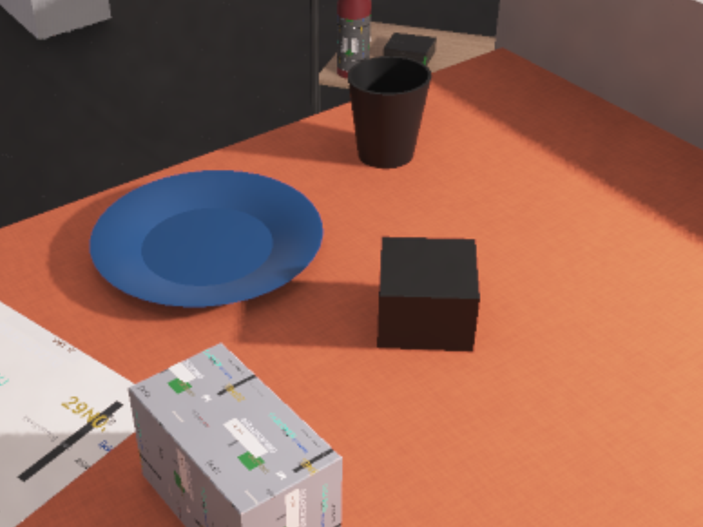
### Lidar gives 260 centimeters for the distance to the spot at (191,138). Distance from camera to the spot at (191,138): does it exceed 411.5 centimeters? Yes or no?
No

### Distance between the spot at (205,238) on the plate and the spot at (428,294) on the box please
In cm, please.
Around 22.5 centimeters

